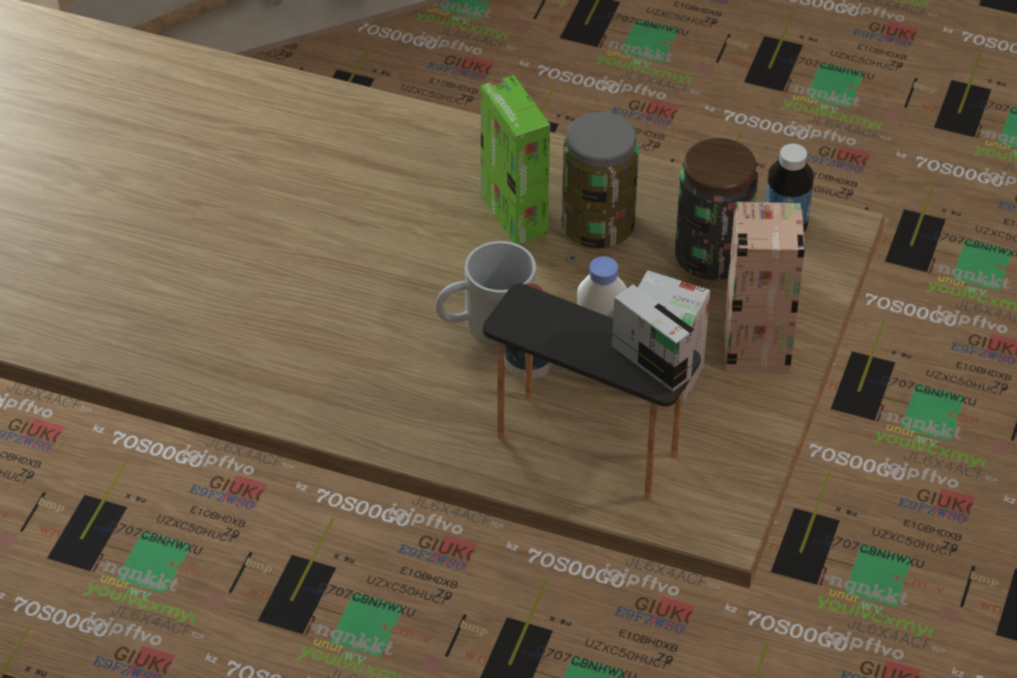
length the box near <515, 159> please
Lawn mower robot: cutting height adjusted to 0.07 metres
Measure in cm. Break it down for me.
Depth ≈ 312.2 cm
Opposite edges: (515, 76), (515, 243)
Apparent size = 243 - 76 = 167 px
Focal length ≈ 2760 px
True size = depth × apparent size / focal length = 312.2 × 167 / 2760 = 18.9 cm
